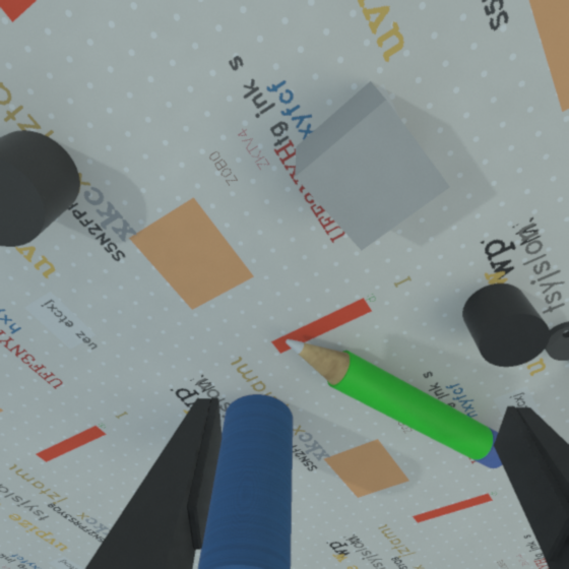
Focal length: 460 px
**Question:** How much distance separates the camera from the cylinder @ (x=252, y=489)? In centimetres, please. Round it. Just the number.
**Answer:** 18

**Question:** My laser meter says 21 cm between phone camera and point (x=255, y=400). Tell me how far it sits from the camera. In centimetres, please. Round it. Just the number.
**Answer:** 21

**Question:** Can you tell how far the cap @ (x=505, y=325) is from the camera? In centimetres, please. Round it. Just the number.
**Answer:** 16

